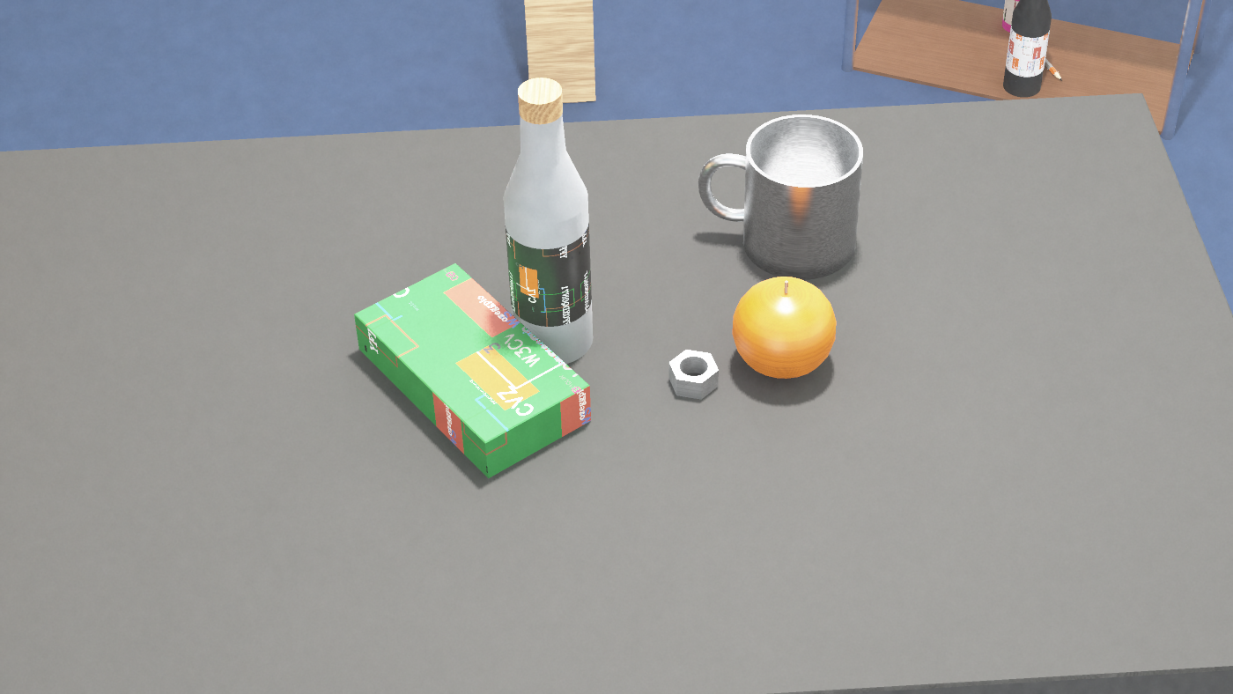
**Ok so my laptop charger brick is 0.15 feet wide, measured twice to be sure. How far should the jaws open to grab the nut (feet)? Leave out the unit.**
0.1

